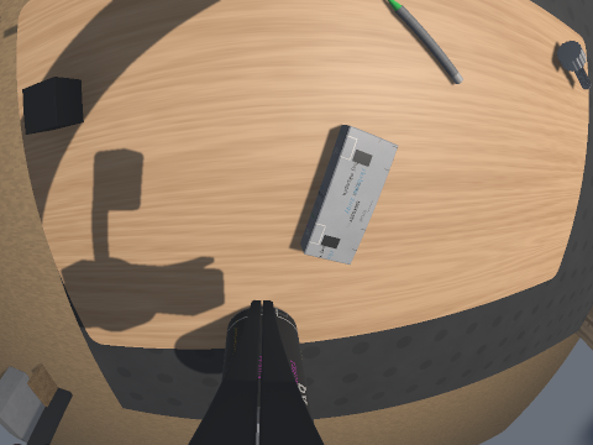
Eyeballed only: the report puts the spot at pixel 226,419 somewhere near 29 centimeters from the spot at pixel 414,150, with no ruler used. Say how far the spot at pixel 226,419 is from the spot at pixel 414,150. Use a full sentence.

Taking depth into account, the spot at pixel 226,419 and the spot at pixel 414,150 are 21.4 centimeters apart.

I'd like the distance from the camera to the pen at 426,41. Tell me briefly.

The pen at 426,41 sits 16.6 centimeters from the camera.

